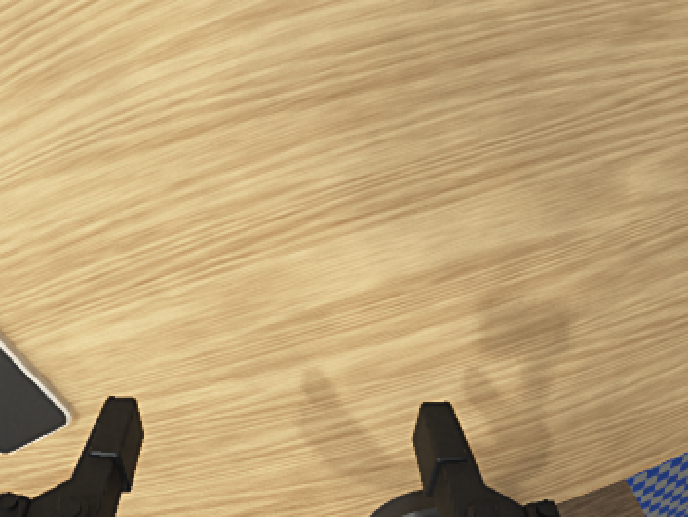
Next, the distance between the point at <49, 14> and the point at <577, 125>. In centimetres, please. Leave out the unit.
23.8
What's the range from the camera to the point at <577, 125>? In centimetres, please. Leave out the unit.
23.9
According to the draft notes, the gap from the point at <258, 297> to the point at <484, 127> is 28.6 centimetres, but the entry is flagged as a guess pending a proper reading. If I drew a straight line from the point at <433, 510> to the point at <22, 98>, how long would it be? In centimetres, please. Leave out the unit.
32.9
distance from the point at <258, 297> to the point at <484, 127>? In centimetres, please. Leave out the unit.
13.2
